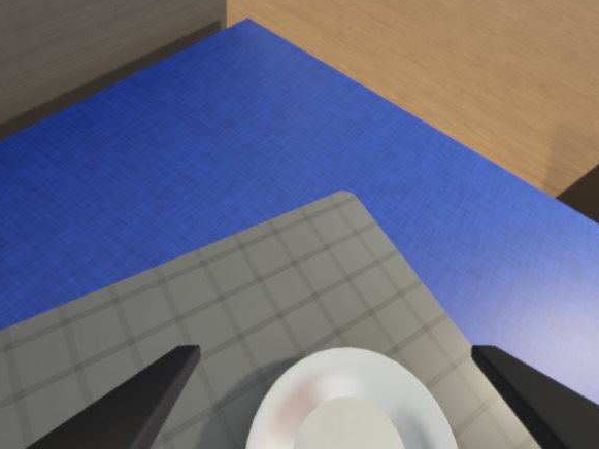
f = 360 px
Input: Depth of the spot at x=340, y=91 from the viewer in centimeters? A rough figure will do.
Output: 52 cm.
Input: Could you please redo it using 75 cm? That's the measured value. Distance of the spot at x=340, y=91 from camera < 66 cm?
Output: No.
